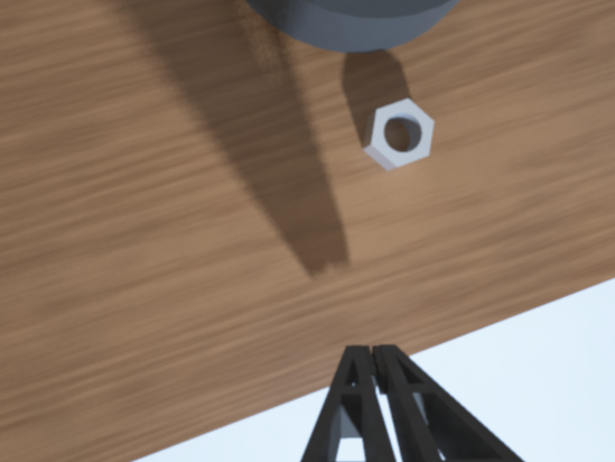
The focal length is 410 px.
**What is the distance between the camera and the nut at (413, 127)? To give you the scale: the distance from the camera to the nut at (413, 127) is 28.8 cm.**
28.8 cm.

